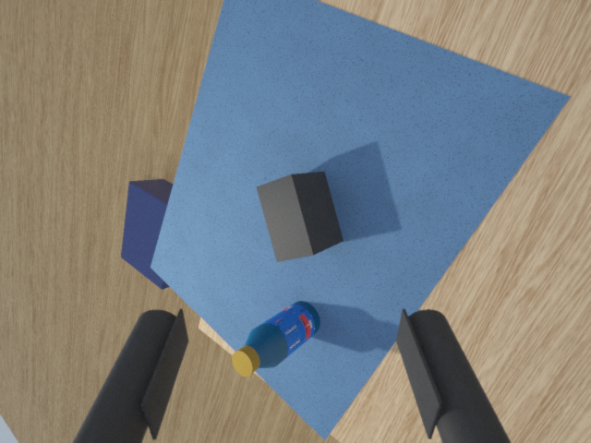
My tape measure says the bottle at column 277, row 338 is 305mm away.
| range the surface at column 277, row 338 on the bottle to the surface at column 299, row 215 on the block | 108mm |
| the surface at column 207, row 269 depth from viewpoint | 440mm |
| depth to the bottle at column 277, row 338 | 305mm |
